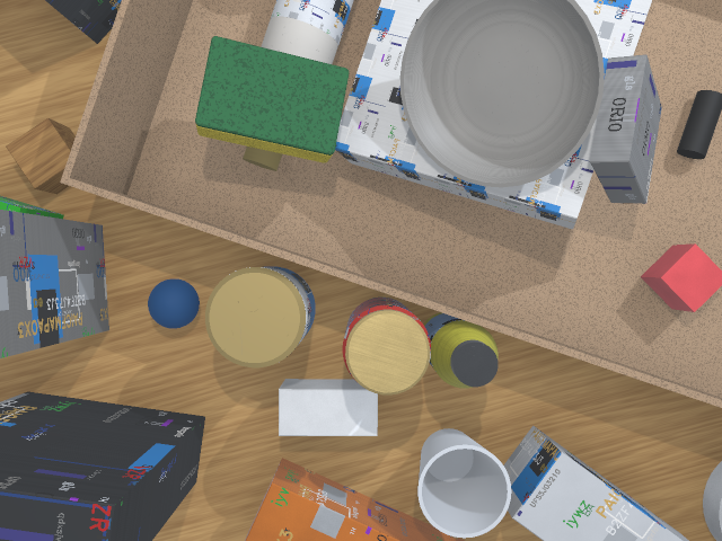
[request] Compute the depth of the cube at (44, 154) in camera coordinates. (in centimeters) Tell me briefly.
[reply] Estimated at 55.2 centimeters.
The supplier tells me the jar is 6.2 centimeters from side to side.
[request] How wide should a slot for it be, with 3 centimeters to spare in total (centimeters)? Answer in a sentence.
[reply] That comes to 9.2 centimeters.
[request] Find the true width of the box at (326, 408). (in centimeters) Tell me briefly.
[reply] 4.7 centimeters wide.
